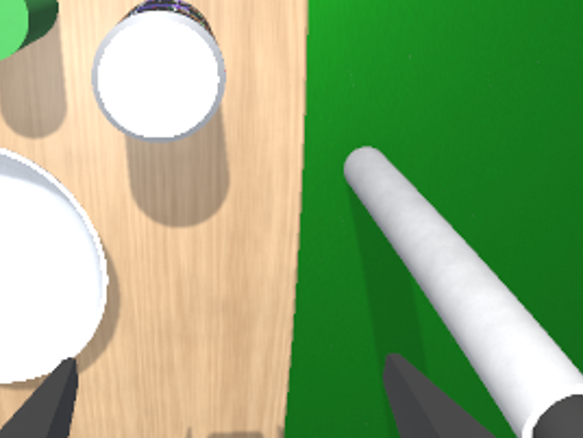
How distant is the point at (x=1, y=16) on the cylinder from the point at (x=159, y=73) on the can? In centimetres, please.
9.8
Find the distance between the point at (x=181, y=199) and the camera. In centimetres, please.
44.9
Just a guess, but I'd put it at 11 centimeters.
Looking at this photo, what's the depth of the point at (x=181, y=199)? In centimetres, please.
44.9
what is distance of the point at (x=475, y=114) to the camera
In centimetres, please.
128.6
